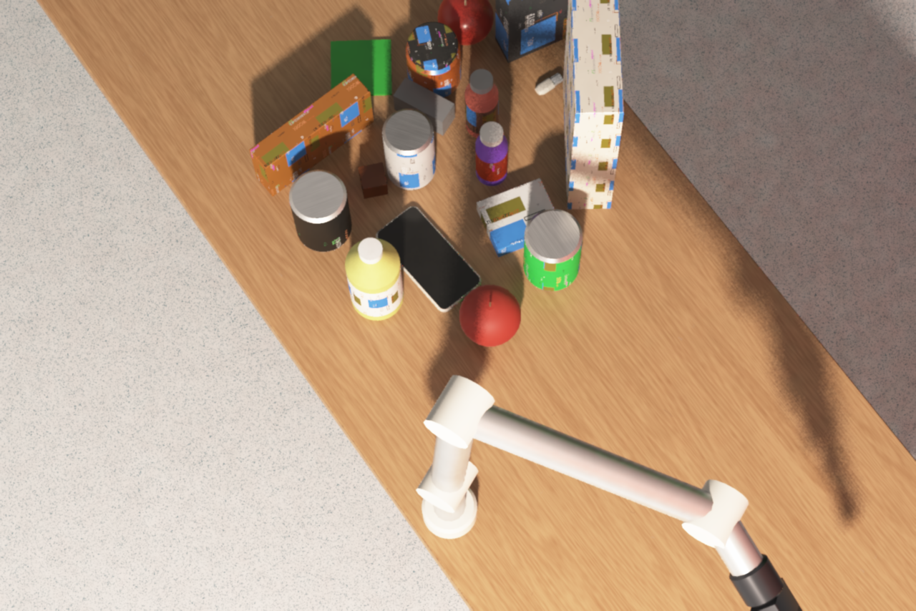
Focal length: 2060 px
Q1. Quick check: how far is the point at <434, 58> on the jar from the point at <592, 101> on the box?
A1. The distance is about 0.32 m.

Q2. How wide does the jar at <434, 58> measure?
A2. Somewhere near 0.07 m.

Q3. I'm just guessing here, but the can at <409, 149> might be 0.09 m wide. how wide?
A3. Close to 0.06 m.

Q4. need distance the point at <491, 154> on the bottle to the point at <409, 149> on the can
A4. About 0.11 m apart.

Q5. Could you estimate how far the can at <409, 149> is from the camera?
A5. I'd estimate 2.64 m.

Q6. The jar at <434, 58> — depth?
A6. Roughly 2.71 m from the viewpoint.

